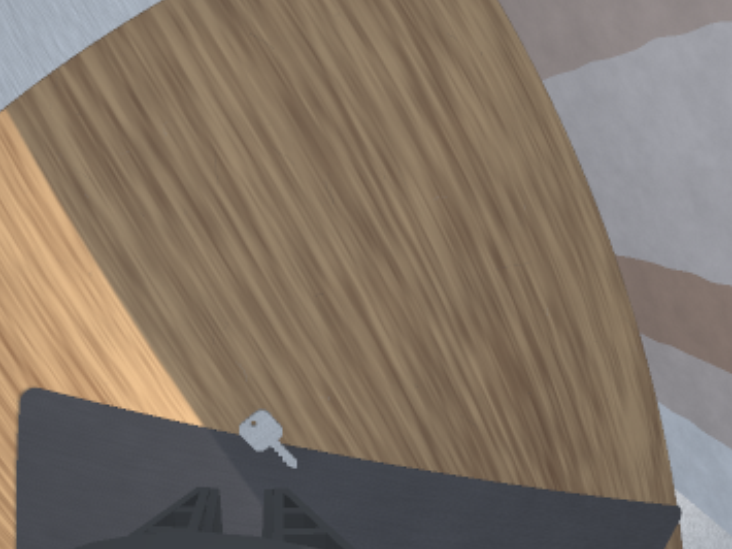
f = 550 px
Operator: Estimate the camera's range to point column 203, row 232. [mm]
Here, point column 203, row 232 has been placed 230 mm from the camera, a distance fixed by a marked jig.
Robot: 230 mm.
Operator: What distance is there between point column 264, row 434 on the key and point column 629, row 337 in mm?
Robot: It comes to 202 mm.
